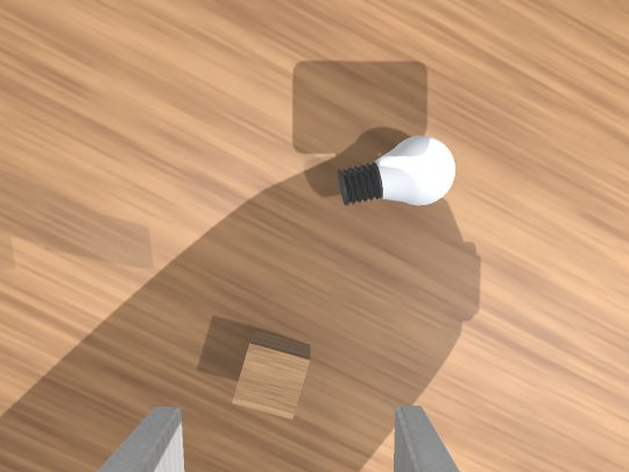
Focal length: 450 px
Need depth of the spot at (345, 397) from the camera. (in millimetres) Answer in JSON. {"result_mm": 218}
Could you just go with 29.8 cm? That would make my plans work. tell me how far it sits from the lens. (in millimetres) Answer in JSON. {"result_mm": 218}
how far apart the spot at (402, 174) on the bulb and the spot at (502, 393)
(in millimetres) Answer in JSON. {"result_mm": 121}
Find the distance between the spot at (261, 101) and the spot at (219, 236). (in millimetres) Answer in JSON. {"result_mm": 66}
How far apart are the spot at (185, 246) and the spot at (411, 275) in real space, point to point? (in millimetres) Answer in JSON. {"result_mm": 109}
